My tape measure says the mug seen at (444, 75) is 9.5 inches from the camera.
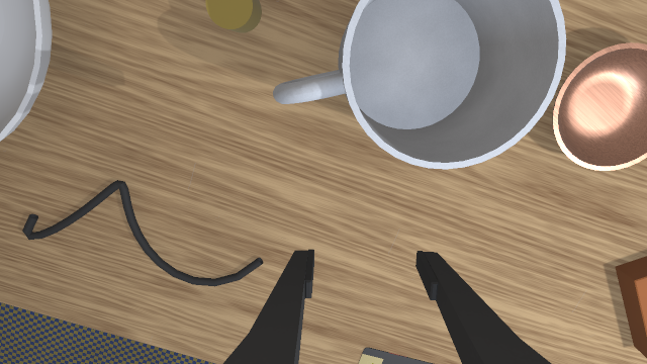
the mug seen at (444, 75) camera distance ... 9.5 inches.
